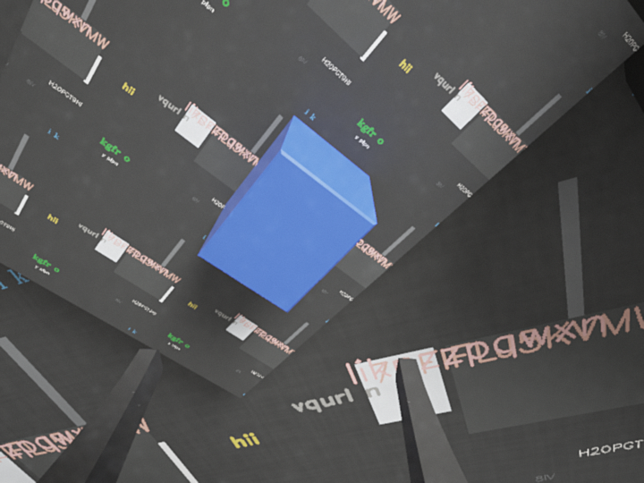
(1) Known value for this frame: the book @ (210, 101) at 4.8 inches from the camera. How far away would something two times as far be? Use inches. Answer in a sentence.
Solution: It works out to 9.6 inches.
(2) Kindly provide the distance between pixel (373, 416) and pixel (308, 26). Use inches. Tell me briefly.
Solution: 7.6 inches
